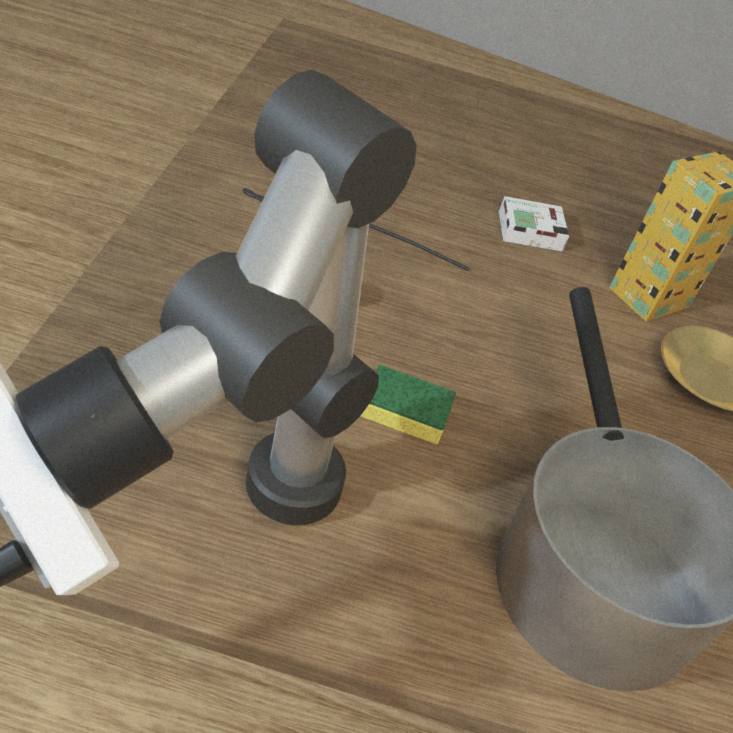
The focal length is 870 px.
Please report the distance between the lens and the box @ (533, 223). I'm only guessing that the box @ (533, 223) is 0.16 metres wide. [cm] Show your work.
Actual span ≈ 9.1 cm
Edges: (500, 218), (566, 229)
Span in the image = √((566 - 500)² + (229 - 218)²) = 67 px
Distance from the camera = focal length · actual span / span in the image = 870 · 9.1 / 67 = 118.2 cm
